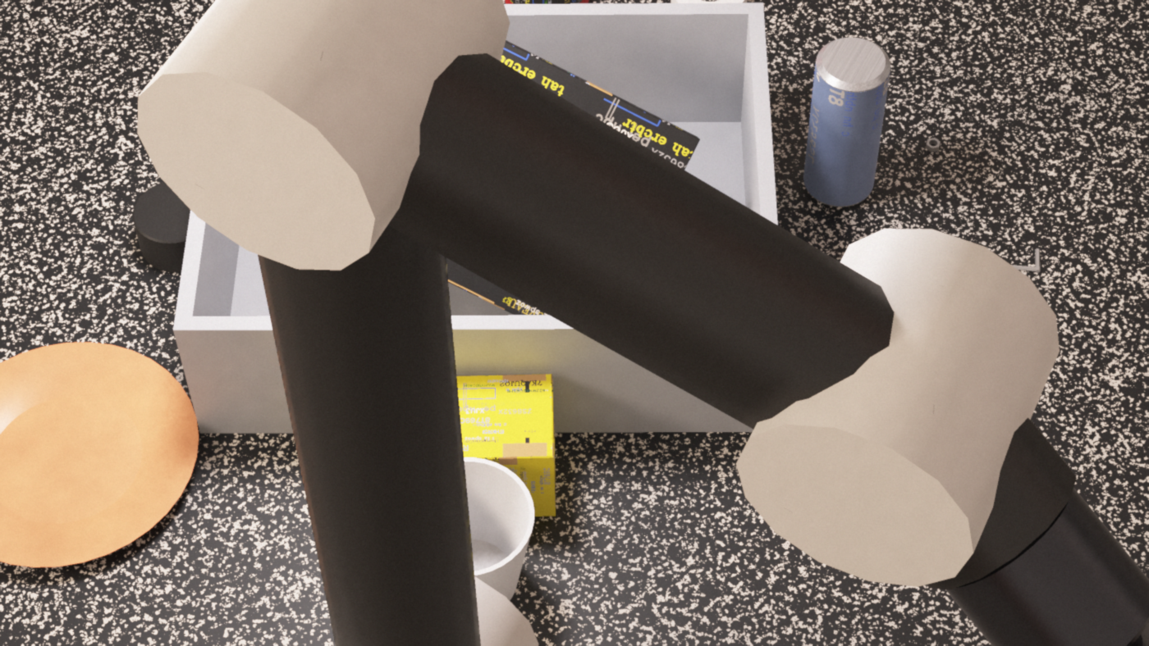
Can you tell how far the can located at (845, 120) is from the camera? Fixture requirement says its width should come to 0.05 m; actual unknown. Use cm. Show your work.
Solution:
Physical span ≈ 5.2 cm
Endpoints: (810, 117), (882, 127)
Span in pixels = √((882 − 810)² + (127 − 117)²) = 73 px
Focal length ≈ 2200 px
Depth = focal length × physical span ÷ span in pixels = 2200 × 5.2 ÷ 73 = 156.7 cm
